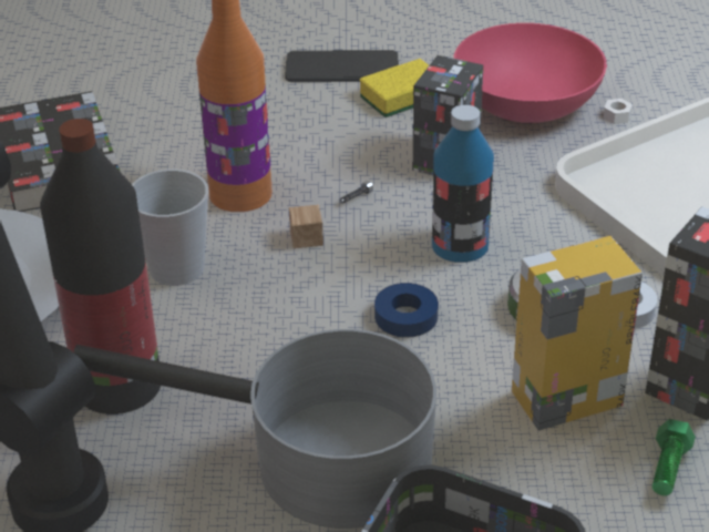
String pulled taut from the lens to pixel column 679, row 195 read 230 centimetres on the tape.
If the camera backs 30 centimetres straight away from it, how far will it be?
260 centimetres.

